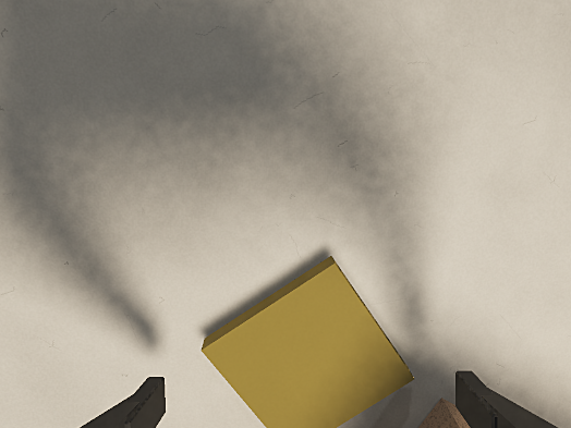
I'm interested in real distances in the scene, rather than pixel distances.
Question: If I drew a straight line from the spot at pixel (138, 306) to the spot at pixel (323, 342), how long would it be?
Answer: It comes to 6.1 cm.

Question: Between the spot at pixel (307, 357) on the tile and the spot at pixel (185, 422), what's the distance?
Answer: Straight line: 5.2 cm.

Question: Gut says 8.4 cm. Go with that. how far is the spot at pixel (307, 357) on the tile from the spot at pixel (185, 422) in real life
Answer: That's roughly 5.2 cm.

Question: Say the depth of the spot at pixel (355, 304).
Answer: Estimated at 13.4 cm.

